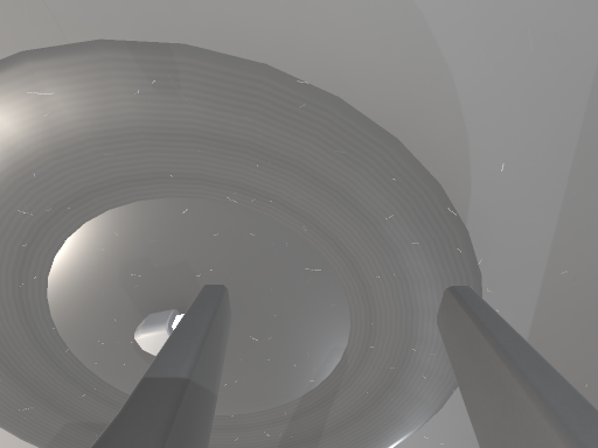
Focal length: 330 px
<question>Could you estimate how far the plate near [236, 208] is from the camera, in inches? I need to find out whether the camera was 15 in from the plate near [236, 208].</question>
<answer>5 in</answer>
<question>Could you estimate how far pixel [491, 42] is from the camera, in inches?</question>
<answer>4.1 in</answer>
